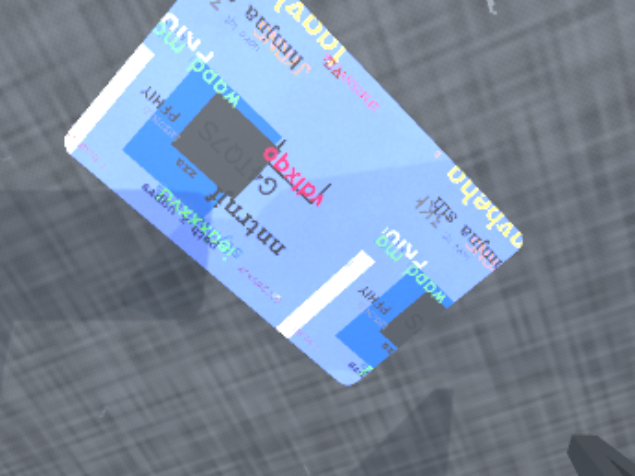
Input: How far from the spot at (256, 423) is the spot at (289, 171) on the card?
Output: ~6.6 cm
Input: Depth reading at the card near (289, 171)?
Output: ~13.3 cm
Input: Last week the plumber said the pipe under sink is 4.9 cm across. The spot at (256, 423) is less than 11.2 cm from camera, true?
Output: no
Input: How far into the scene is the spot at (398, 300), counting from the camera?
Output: ~14.5 cm
